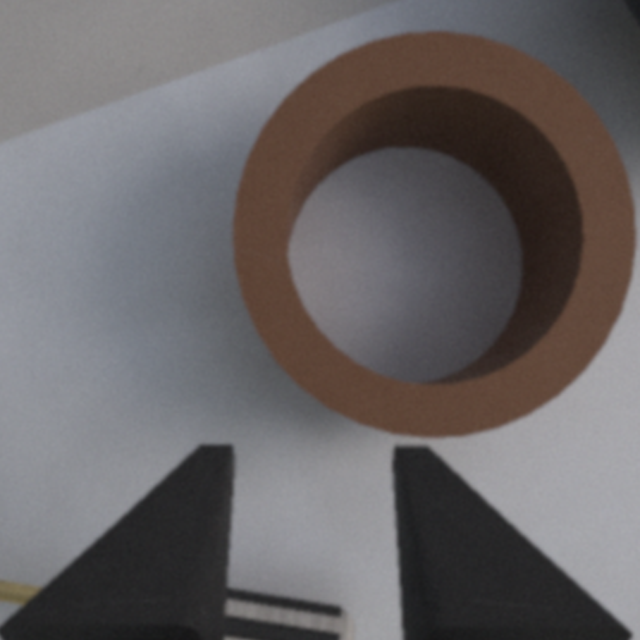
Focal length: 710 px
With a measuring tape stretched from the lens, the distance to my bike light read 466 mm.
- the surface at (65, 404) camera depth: 224 mm
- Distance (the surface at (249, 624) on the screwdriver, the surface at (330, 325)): 95 mm
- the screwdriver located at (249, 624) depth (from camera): 198 mm
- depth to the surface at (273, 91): 235 mm
